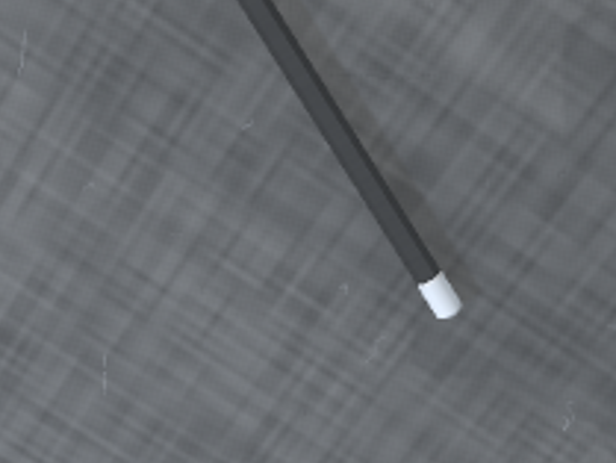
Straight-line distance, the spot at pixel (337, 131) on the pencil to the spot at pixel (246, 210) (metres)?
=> 0.041
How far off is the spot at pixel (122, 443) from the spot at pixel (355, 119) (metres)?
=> 0.14
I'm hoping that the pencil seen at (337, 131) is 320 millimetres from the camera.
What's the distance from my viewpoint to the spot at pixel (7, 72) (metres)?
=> 0.312
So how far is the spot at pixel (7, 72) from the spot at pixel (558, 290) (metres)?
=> 0.194
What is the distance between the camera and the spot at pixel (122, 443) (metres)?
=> 0.345
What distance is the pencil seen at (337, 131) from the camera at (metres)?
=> 0.308
